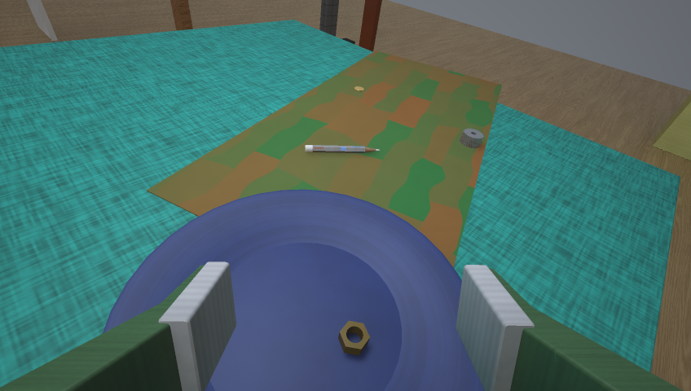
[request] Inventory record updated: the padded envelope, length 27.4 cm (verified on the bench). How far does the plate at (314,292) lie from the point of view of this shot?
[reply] Approximately 26.3 cm.
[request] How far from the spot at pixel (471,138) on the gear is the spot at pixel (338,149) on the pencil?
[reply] About 20.5 cm, straight-line.
